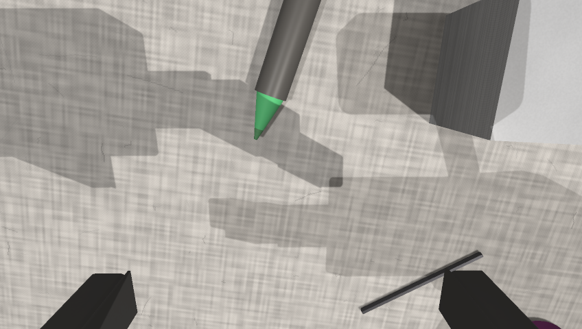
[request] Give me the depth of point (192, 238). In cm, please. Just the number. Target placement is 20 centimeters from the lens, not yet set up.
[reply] 18.6
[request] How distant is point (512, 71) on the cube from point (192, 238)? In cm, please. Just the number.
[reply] 17.3
